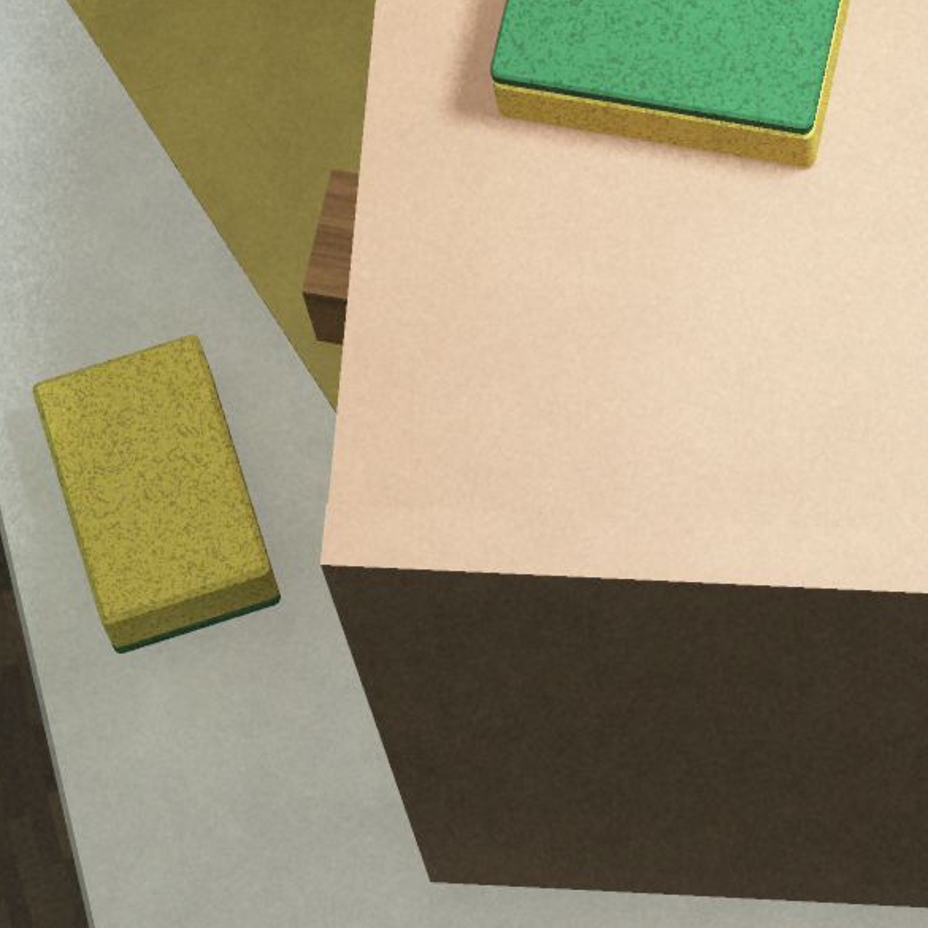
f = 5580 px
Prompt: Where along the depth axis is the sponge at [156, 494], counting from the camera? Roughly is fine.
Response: approx. 1.8 m

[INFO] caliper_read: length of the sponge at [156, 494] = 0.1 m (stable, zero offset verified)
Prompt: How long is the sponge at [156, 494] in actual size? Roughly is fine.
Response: 0.1 m

